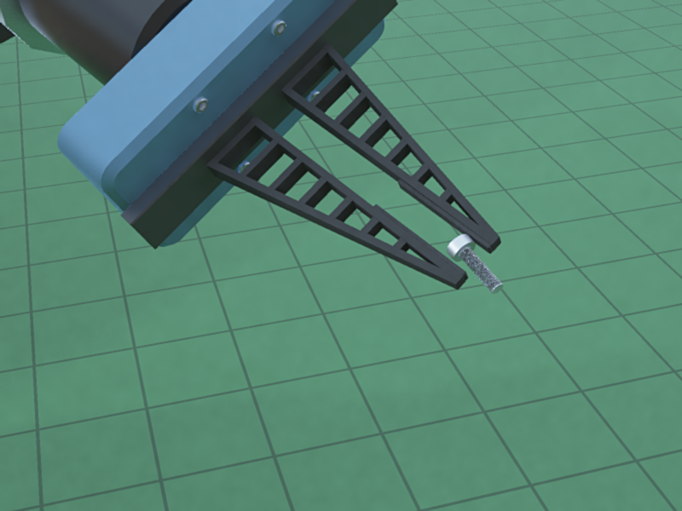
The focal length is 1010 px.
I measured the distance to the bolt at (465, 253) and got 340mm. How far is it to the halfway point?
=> That would be 170mm.
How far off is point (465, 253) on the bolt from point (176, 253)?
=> A straight line from point (465, 253) on the bolt to point (176, 253) would be 436mm long.
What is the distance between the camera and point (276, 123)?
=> Seen from the camera, point (276, 123) lies at a depth of 398mm.
